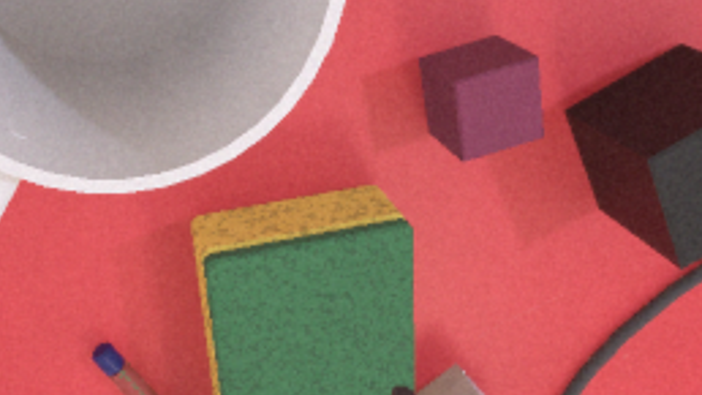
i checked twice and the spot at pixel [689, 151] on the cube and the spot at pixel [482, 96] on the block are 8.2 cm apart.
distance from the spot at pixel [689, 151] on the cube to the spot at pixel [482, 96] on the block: 8.2 cm
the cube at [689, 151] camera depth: 32.8 cm
